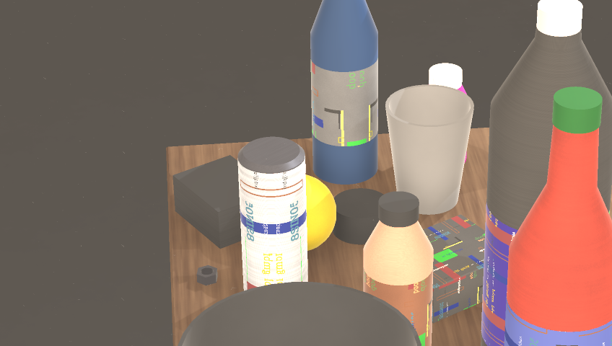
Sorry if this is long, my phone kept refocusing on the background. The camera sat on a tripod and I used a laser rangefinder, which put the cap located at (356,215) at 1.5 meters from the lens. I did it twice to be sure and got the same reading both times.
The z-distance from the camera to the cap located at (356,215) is 1.5 meters.
